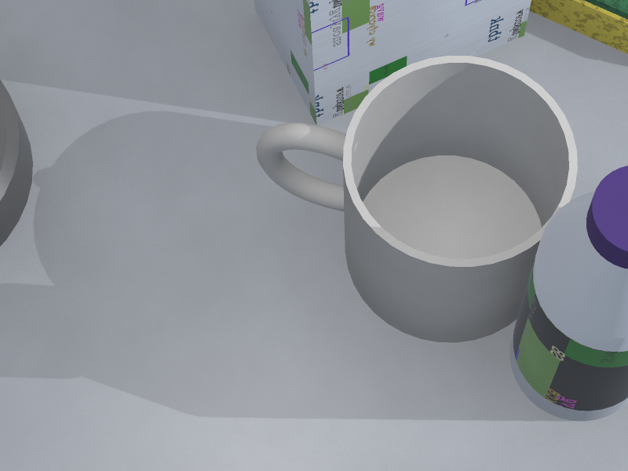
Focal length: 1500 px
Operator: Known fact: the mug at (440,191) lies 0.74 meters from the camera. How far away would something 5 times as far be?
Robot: 3.7 meters
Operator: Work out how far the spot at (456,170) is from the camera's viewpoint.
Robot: 0.744 meters
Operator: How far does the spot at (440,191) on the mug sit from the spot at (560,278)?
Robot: 0.163 meters
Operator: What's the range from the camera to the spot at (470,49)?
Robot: 0.763 meters
